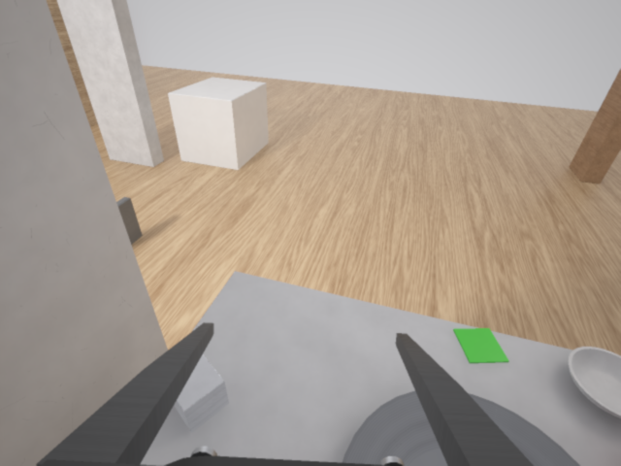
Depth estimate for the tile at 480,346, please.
The range from the camera to the tile at 480,346 is 402 millimetres.
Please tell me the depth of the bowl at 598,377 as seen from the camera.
The range from the camera to the bowl at 598,377 is 372 millimetres.
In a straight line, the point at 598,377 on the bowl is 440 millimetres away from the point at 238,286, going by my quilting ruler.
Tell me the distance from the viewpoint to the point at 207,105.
The point at 207,105 is at a depth of 1970 millimetres.
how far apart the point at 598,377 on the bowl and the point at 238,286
Measured in 3D, the distance from the point at 598,377 on the bowl to the point at 238,286 is 440 millimetres.
